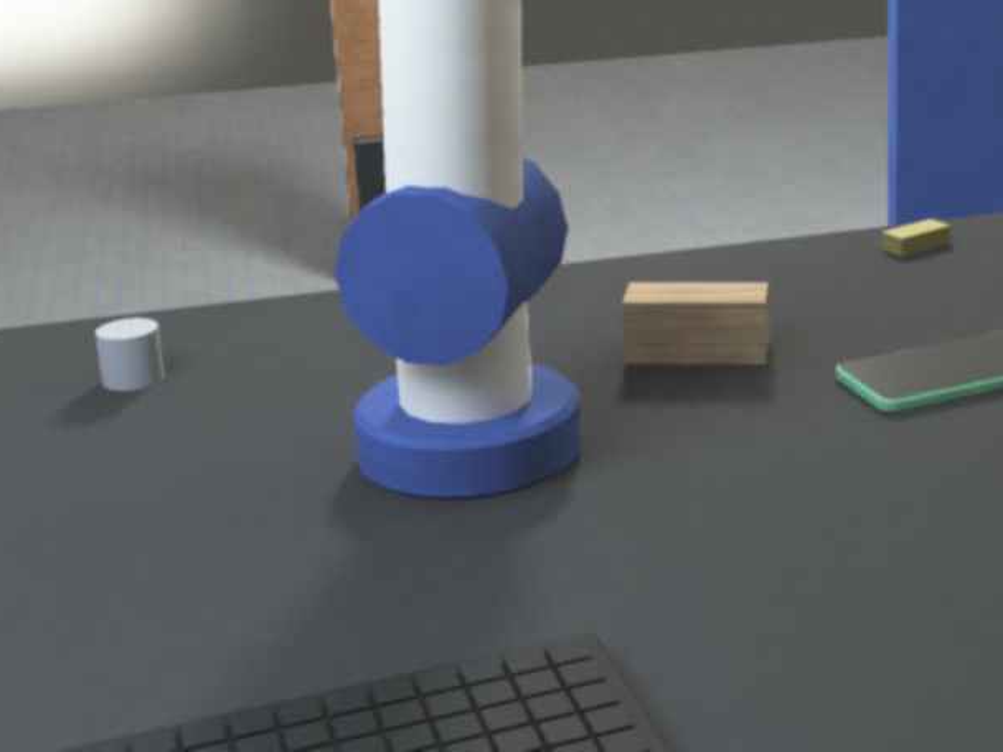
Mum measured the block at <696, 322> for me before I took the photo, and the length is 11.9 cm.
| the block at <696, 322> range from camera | 146.3 cm |
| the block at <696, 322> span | 11.9 cm |
